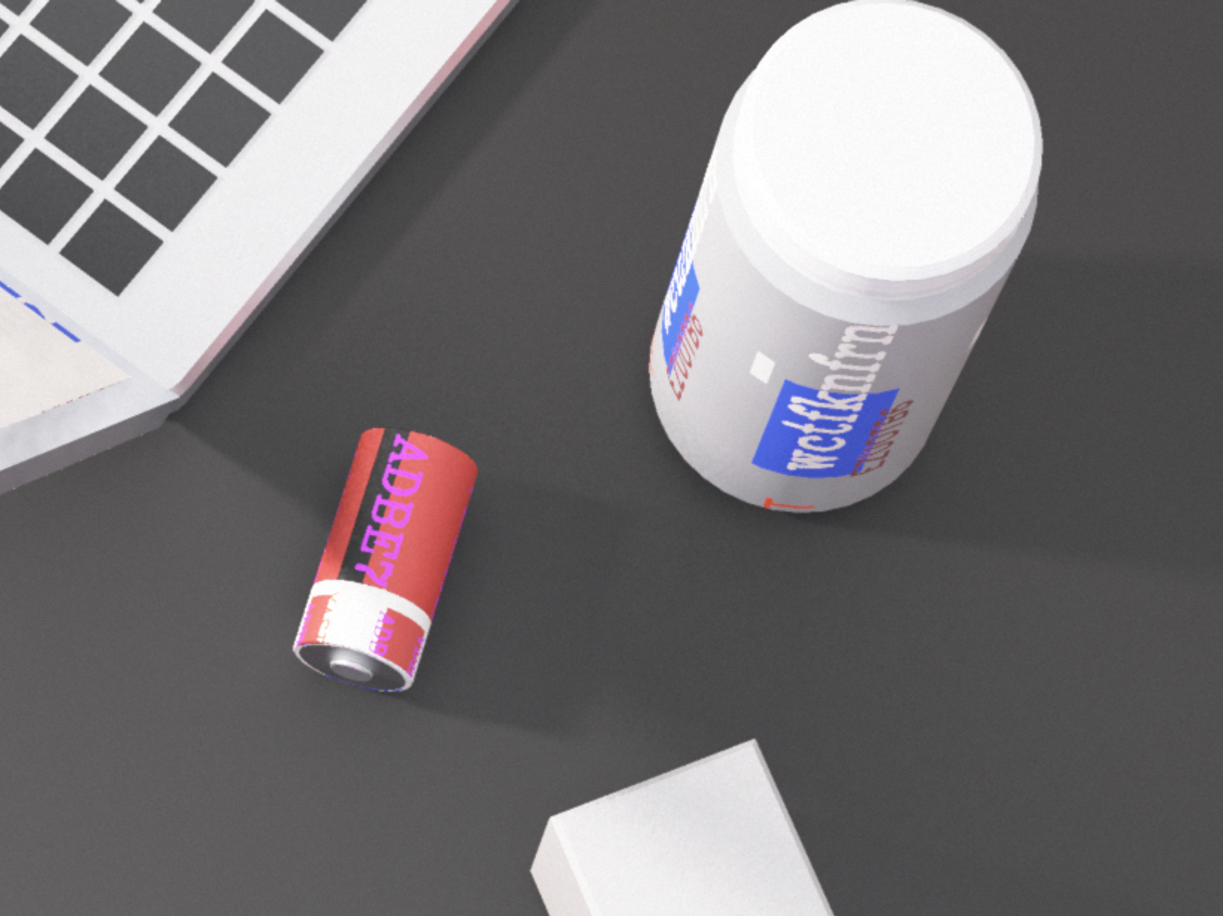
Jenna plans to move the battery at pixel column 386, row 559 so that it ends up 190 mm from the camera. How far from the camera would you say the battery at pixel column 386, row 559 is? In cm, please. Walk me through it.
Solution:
Physical size ~ 5.4 cm
Opposite edges: (347, 683), (425, 436)
Apparent size = sqrt((425 - 347)**2 + (683 - 436)**2) = 259 px
Focal length ~ 5180 px
Distance from the camera = focal length * physical size / apparent size = 5180 * 5.4 / 259 = 108.0 cm
